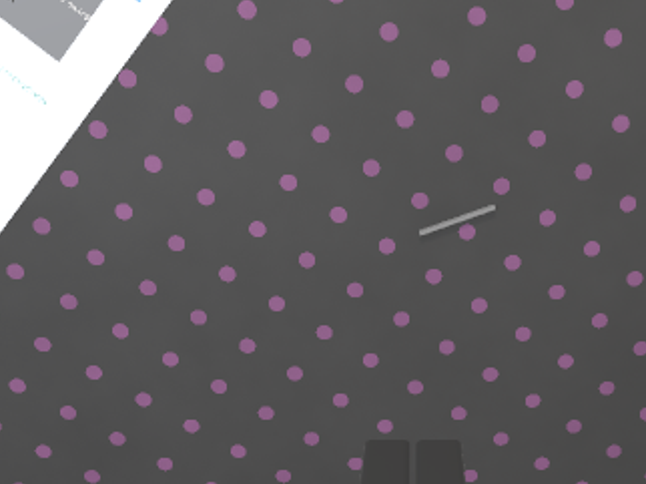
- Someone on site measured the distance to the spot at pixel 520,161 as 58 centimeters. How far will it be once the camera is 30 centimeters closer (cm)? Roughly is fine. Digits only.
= 28
